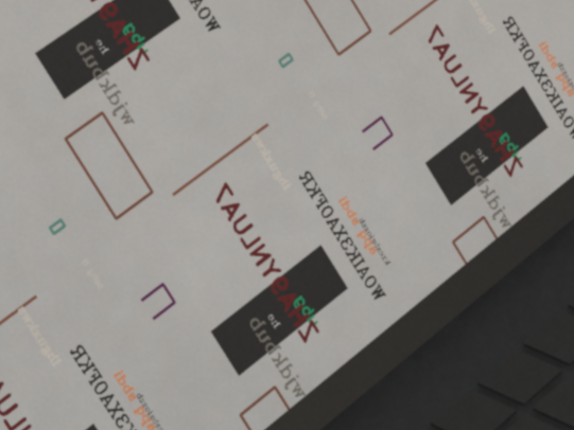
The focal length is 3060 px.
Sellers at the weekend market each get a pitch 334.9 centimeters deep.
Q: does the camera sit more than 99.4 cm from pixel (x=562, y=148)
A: Nope
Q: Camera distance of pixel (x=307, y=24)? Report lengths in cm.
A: 81.8 cm from the camera.
